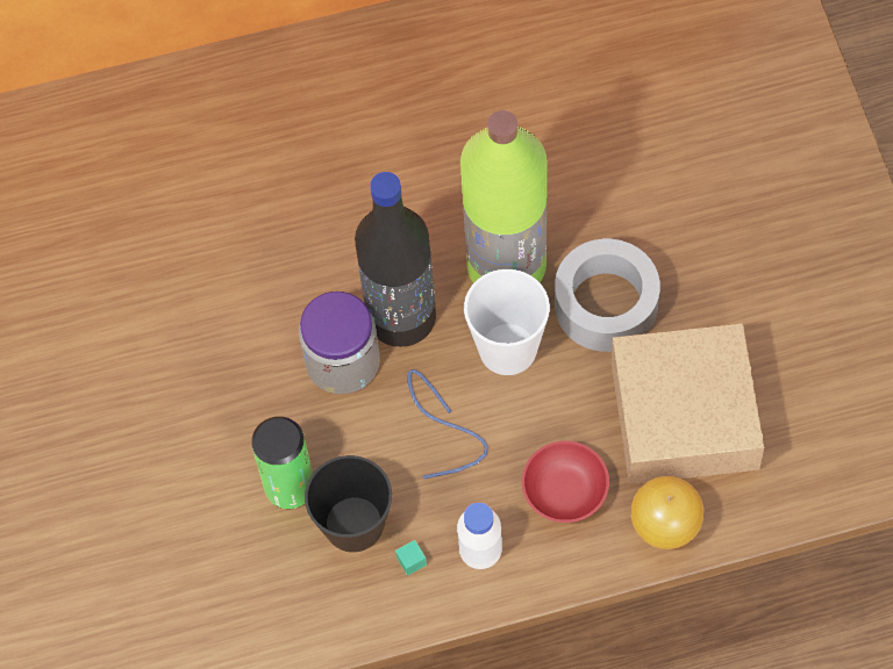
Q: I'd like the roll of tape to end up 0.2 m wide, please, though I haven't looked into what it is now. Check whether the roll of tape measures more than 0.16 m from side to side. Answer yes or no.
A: no
